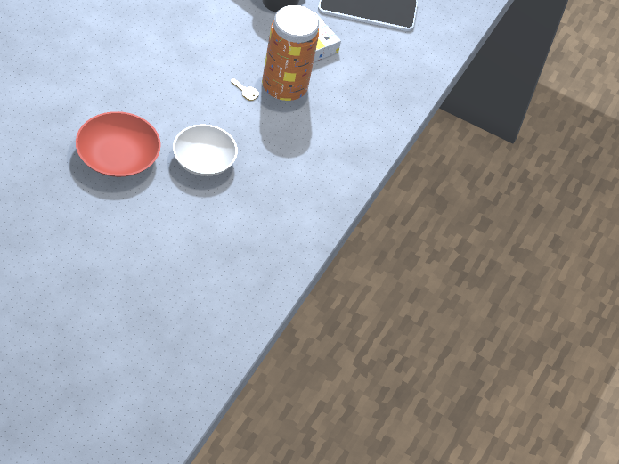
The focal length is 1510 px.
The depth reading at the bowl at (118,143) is 2.1 m.
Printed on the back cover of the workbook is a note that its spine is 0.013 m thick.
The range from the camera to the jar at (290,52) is 2.2 m.
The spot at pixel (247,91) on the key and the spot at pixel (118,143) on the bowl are 0.2 m apart.
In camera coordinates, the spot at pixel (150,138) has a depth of 2.1 m.
